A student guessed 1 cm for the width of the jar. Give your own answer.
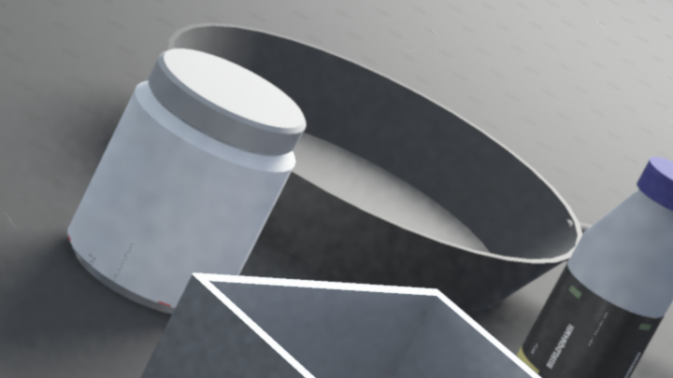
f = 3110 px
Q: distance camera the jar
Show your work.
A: Real size ≈ 7.8 cm
Edge pixels: (108, 144), (265, 222)
Size in pixels = √((265 − 108)² + (222 − 144)²) = 175 px
Distance = focal length × real size ÷ size in pixels = 3110 × 7.8 ÷ 175 = 138.6 cm
